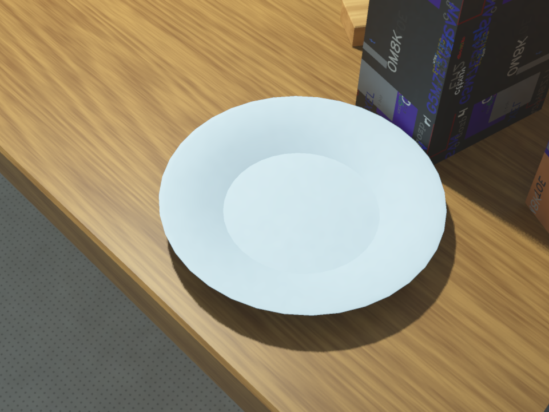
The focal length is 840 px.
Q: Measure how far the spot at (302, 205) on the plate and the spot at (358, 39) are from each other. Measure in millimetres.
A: 142 mm
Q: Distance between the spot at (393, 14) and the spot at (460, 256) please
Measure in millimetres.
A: 129 mm
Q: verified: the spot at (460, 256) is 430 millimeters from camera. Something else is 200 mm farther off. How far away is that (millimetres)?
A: 630 mm
